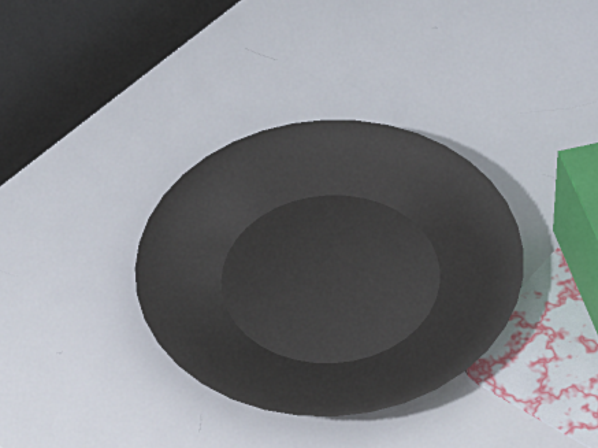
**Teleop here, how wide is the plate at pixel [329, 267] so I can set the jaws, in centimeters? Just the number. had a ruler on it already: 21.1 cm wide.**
21.1

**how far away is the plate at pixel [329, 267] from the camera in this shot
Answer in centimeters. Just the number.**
113.3

